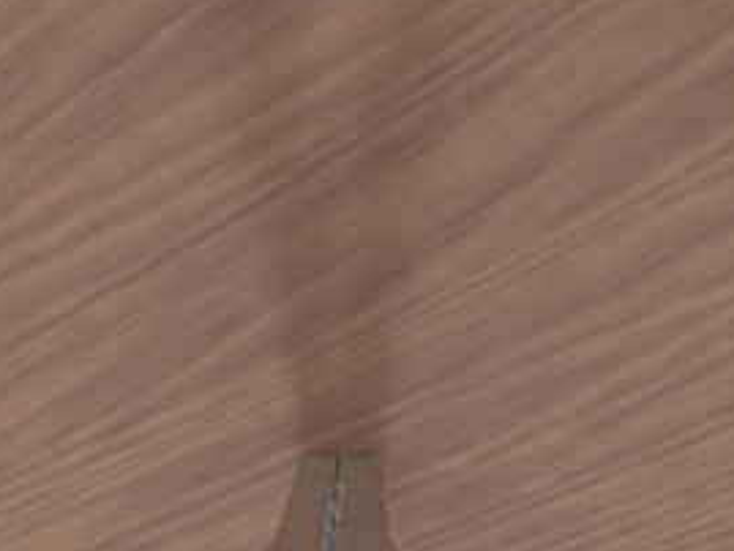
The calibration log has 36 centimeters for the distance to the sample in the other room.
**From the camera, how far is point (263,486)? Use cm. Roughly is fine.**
14 centimeters

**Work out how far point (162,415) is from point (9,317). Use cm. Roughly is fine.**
3 centimeters

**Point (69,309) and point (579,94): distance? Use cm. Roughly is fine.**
9 centimeters

